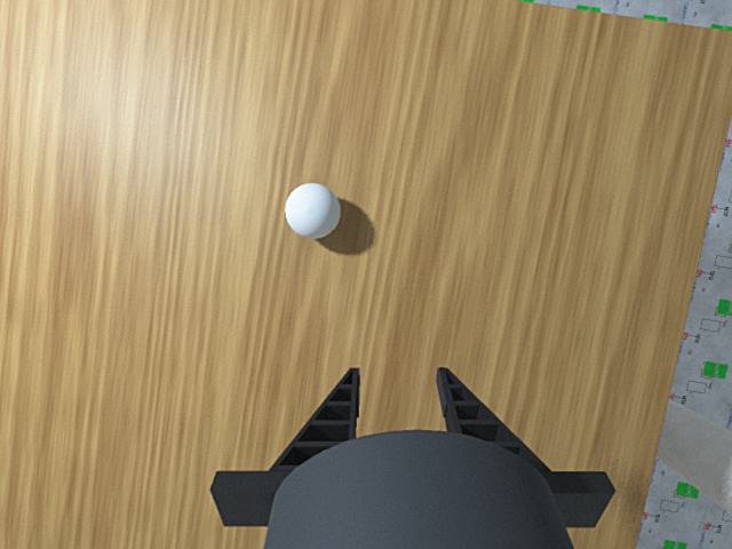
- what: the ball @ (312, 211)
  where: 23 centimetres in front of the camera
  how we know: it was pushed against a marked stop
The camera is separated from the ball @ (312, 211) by 23 centimetres.
